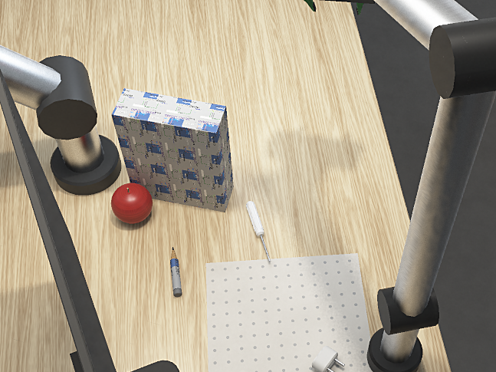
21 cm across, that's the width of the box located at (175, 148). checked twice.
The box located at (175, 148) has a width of 21 cm.
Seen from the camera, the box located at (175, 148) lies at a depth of 139.8 cm.
